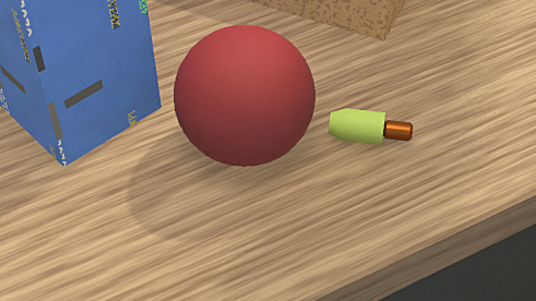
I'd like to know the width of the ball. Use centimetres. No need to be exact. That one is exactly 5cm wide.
5cm

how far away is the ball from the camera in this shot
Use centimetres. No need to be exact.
approximately 34cm

